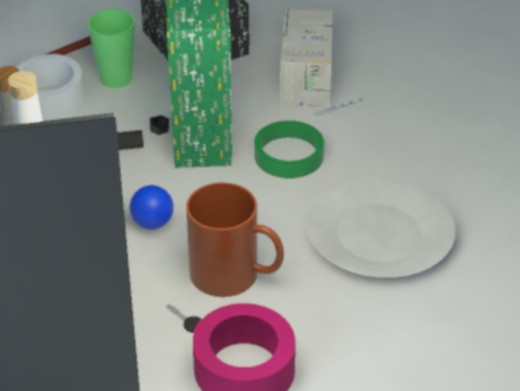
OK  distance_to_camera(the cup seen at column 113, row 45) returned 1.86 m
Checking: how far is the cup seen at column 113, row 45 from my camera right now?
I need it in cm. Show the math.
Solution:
Distance ≈ 186.0 cm (from the question)
So the depth is 186.0 cm.
